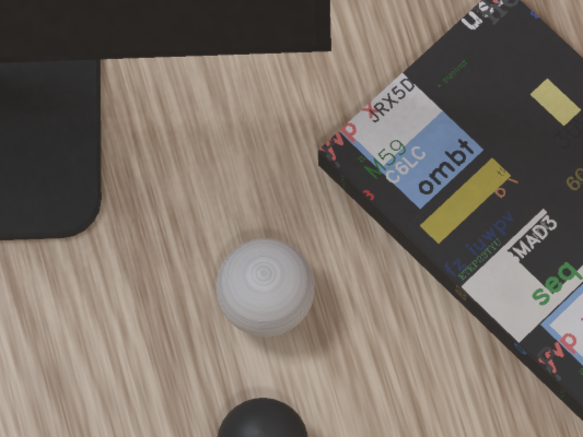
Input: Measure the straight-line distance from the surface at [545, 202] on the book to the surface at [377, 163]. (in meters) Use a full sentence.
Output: Measured in 3D, the distance from the surface at [545, 202] on the book to the surface at [377, 163] is 0.11 meters.
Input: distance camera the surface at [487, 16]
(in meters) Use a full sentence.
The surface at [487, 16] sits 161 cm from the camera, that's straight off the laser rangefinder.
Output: The distance between the lens and the surface at [487, 16] is 1.61 meters.
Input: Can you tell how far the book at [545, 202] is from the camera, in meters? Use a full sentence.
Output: The distance between the lens and the book at [545, 202] is 1.57 meters.
